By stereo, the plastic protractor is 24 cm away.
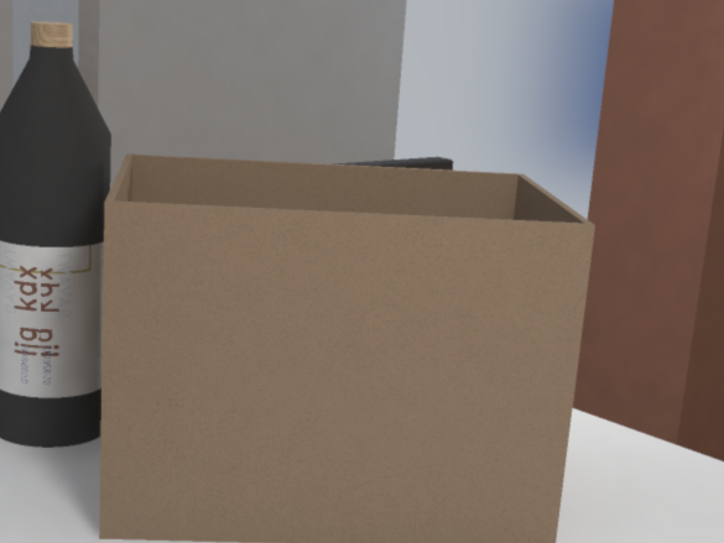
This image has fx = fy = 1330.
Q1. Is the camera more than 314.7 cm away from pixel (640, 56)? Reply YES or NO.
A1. NO

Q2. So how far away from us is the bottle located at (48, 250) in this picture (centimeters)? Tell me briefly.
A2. Relative to the camera, the bottle located at (48, 250) sits at a depth of 95.6 cm.

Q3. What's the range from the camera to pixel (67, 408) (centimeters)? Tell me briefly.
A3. Pixel (67, 408) sits 98.8 cm from the camera.

